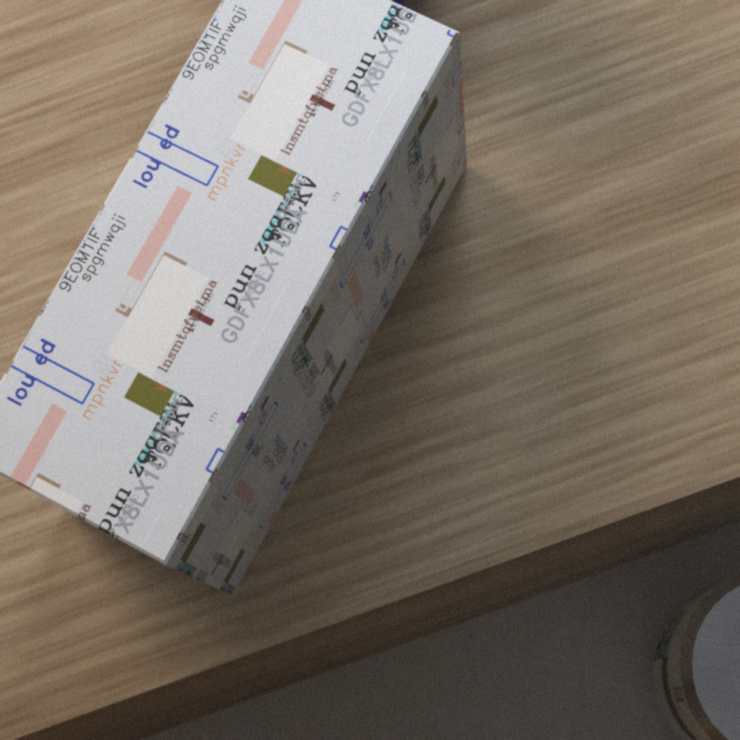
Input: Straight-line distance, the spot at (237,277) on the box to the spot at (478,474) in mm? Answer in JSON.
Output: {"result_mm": 123}
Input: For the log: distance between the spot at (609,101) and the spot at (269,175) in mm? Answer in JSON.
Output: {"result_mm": 151}
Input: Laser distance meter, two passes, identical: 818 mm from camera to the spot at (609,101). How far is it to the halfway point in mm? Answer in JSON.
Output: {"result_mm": 409}
